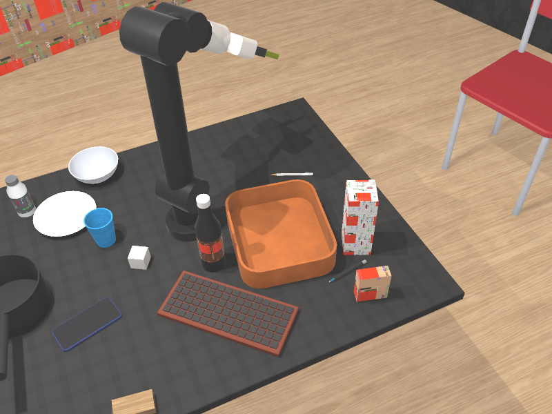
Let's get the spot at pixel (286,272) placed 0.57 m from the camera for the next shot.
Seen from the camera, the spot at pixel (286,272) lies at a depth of 1.36 m.
